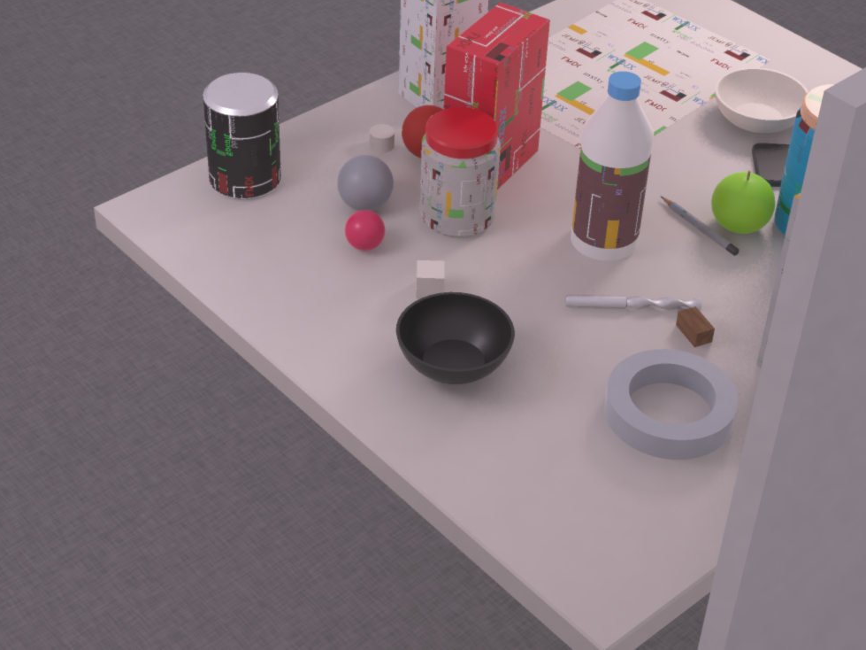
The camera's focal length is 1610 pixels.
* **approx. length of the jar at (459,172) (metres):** 0.13
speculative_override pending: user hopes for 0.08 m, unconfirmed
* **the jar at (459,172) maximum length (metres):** 0.13
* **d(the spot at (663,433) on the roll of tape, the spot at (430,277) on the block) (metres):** 0.28
